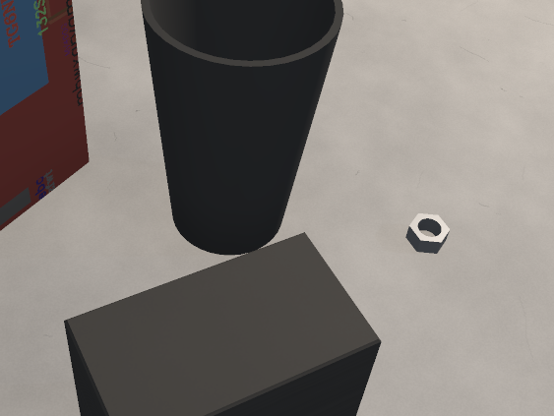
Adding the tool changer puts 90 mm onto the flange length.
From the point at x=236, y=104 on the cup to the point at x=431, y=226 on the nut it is 135 mm.
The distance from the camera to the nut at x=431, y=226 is 384 mm.
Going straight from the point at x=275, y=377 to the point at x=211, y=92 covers 104 mm.
